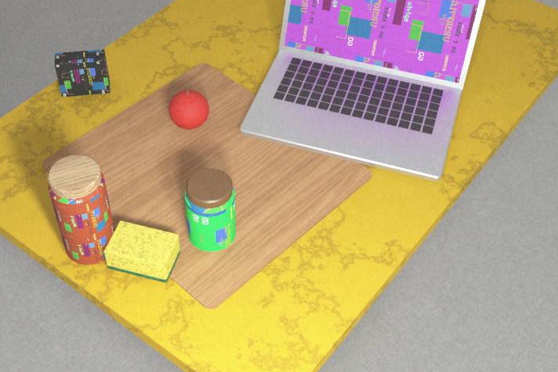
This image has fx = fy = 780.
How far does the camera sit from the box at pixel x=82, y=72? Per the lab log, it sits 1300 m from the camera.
Roughly 1268mm. The 1300 m figure must have the wrong number or unit.
